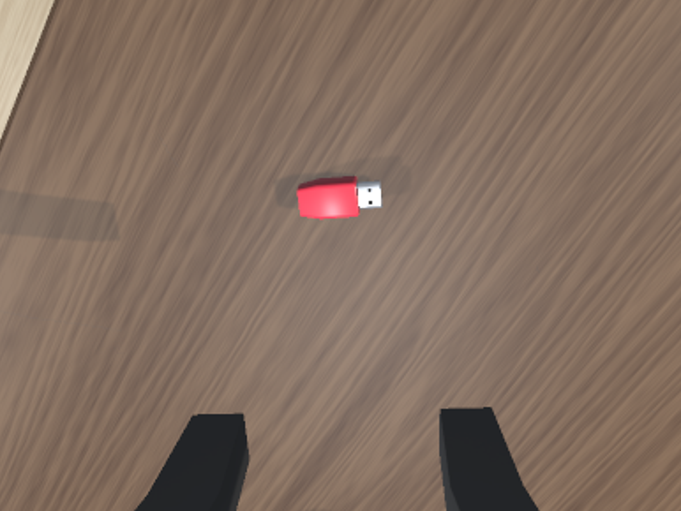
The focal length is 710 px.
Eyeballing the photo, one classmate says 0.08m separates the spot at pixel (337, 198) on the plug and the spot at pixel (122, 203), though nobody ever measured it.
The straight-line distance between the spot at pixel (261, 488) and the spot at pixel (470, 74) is 0.17m.
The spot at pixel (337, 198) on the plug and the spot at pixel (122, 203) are 0.07m apart.
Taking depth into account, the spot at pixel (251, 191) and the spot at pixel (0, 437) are 0.14m apart.
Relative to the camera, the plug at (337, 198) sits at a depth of 0.21m.
